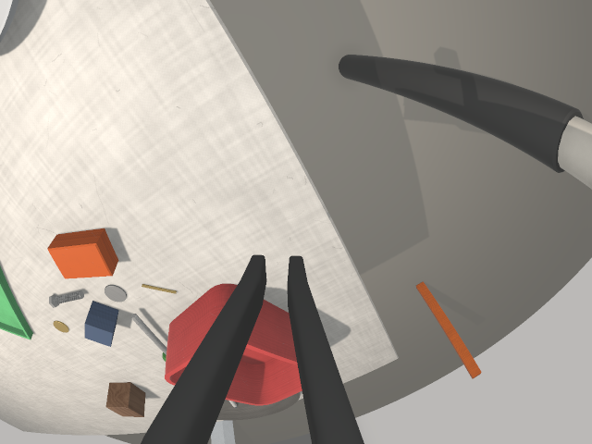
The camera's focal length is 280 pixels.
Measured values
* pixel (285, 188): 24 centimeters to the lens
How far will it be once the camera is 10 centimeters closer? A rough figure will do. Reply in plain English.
Going by the figure you gave, it's 14 centimeters.
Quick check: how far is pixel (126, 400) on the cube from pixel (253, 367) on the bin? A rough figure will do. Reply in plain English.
Measured point to point, pixel (126, 400) on the cube and pixel (253, 367) on the bin are 26 centimeters apart.
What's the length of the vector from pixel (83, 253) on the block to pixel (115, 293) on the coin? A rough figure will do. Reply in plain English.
The 3D distance between pixel (83, 253) on the block and pixel (115, 293) on the coin comes to 8 centimeters.
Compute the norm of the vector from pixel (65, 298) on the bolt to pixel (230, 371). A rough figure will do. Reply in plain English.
Measured in 3D, the distance from pixel (65, 298) on the bolt to pixel (230, 371) is 30 centimeters.
